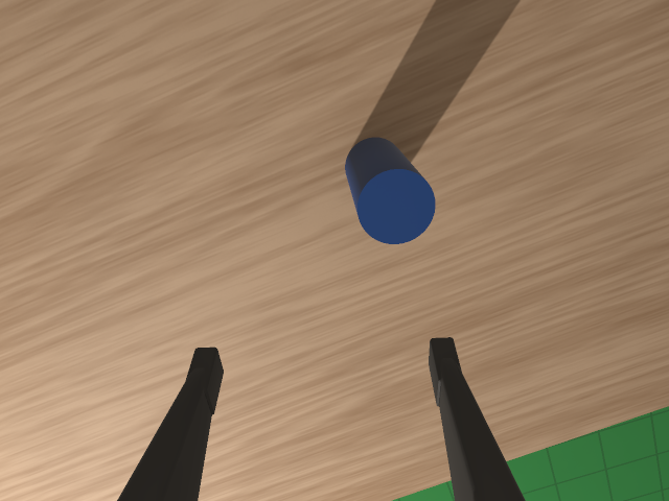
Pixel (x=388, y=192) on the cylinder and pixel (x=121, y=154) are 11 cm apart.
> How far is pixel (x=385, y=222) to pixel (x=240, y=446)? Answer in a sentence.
Pixel (x=385, y=222) and pixel (x=240, y=446) are 15.7 cm apart.
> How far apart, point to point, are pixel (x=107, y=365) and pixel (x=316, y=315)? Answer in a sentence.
Measured point to point, pixel (x=107, y=365) and pixel (x=316, y=315) are 9.8 cm apart.
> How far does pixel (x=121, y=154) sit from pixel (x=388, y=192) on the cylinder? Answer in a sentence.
Measured in 3D, the distance from pixel (x=388, y=192) on the cylinder to pixel (x=121, y=154) is 11 cm.
